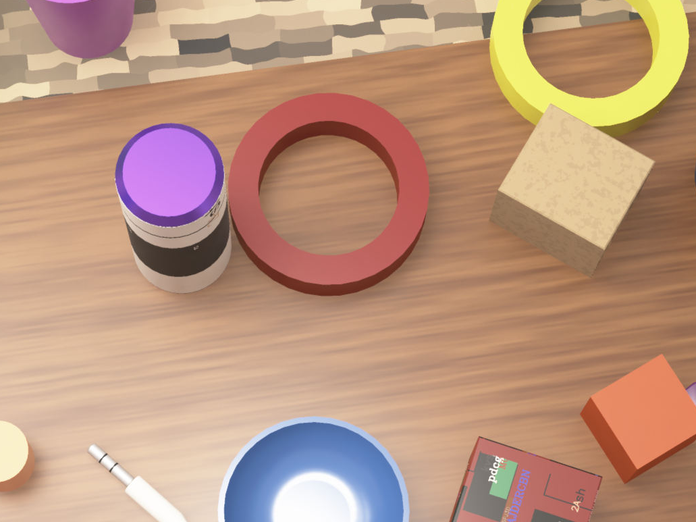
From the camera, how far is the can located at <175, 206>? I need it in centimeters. 104.8 centimetres
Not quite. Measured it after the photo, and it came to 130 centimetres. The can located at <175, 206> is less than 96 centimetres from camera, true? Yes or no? no
